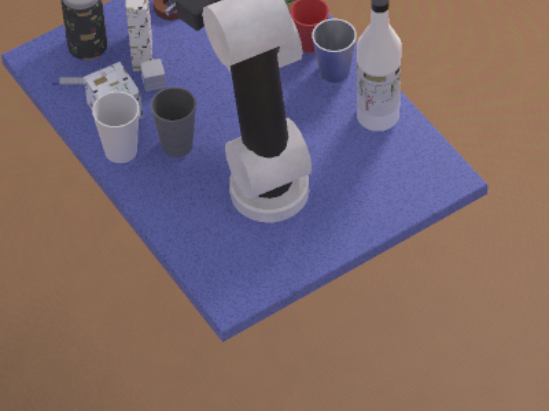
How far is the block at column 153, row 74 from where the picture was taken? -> 409 centimetres
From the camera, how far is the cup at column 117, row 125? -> 402 centimetres
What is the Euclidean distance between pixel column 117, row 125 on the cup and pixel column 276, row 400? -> 84 centimetres
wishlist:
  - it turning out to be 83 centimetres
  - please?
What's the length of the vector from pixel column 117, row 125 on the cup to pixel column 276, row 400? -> 84 centimetres
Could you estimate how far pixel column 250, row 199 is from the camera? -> 391 centimetres
